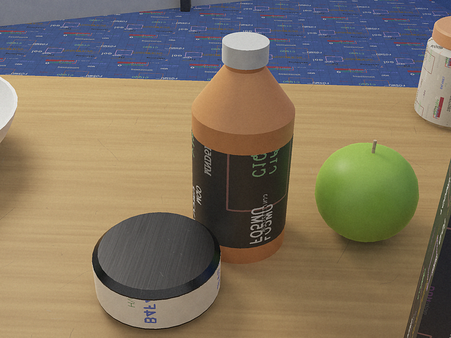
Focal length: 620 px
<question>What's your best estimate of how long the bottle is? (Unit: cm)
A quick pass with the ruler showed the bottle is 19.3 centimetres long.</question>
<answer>19.3</answer>
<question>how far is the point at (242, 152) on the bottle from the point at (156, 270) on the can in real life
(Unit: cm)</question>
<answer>10.9</answer>
